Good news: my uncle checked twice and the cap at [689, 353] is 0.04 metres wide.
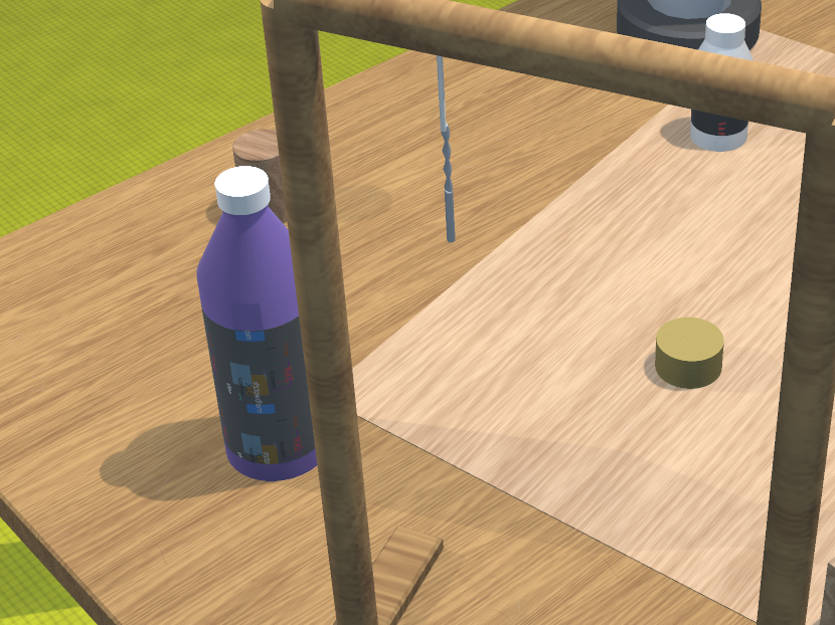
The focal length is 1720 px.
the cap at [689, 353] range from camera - 1.04 metres
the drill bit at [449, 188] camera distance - 0.69 metres
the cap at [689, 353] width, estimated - 0.04 metres
